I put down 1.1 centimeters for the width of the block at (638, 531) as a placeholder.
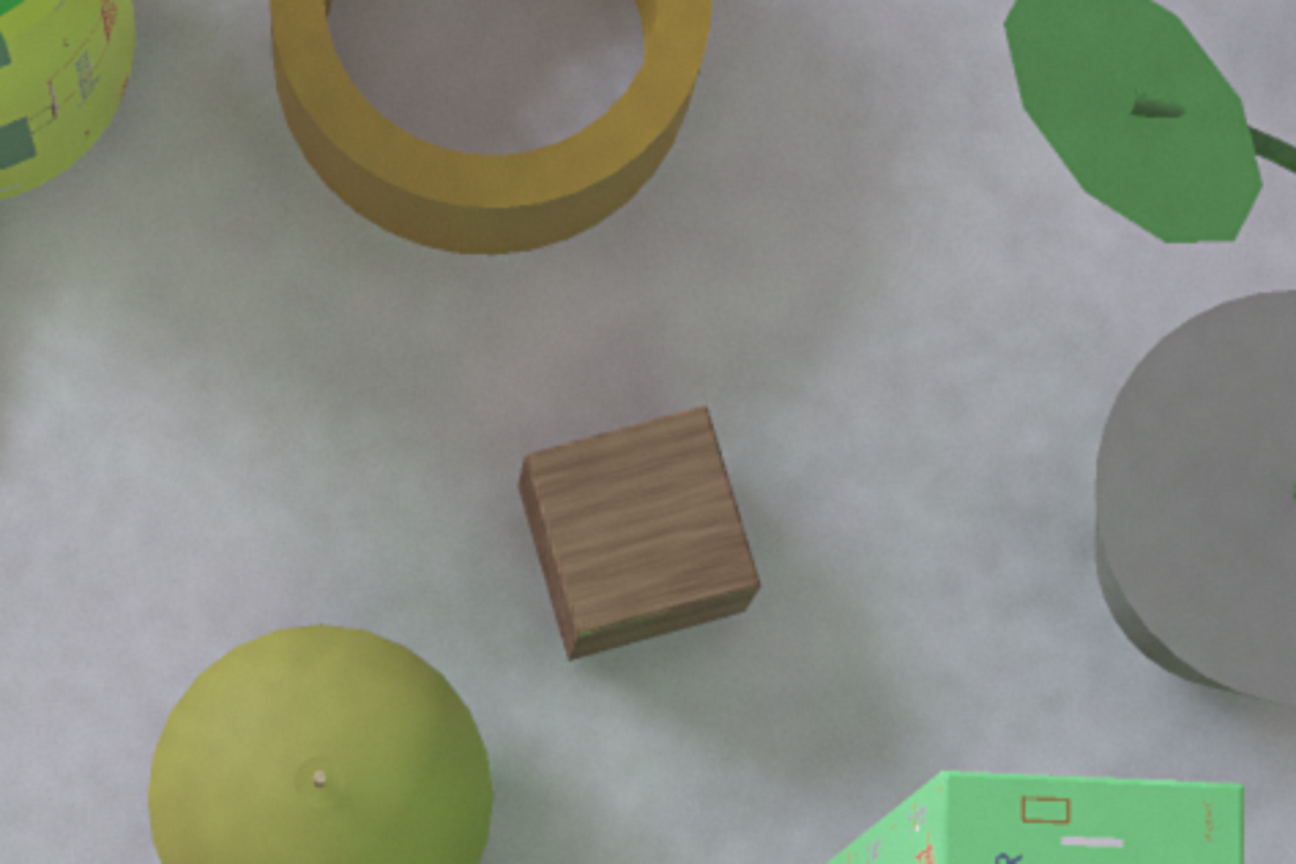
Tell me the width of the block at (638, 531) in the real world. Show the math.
Distance from the camera ~ 97.9 cm
Edges: (539, 560), (736, 504)
Size in pixels = sqrt((736 - 539)**2 + (560 - 504)**2) = 205 px
Focal length ~ 4400 px
Physical size = distance from the camera * size in pixels / focal length = 97.9 * 205 / 4400 = 4.6 cm
